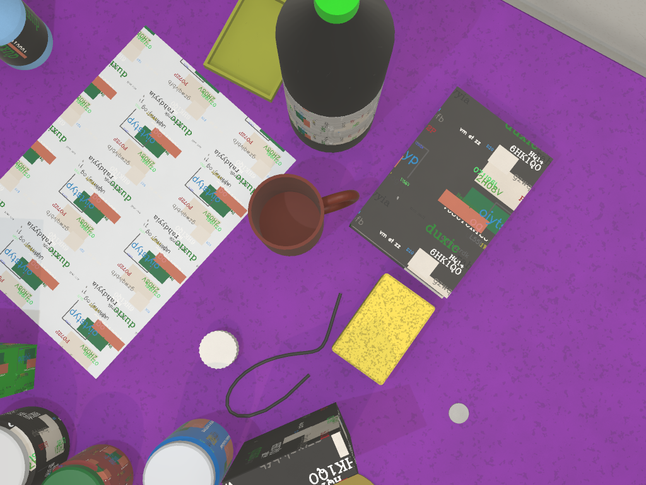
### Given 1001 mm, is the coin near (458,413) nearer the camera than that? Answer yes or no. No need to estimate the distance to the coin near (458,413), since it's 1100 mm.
no

